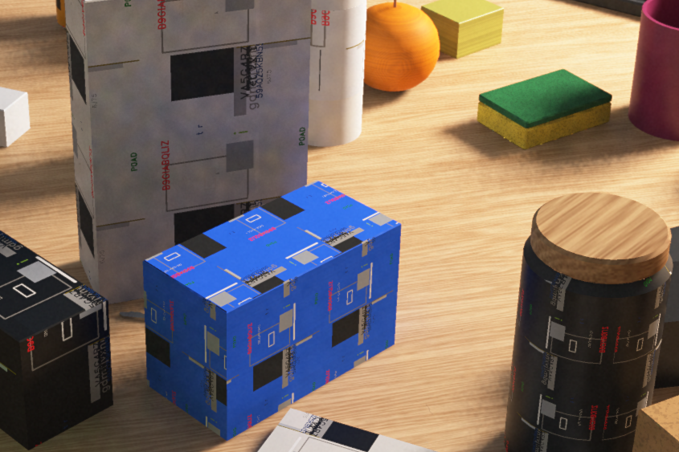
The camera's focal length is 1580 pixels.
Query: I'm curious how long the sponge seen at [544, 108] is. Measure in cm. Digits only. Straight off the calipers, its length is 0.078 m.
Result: 7.8
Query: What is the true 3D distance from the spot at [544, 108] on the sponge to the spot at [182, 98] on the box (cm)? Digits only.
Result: 28.4
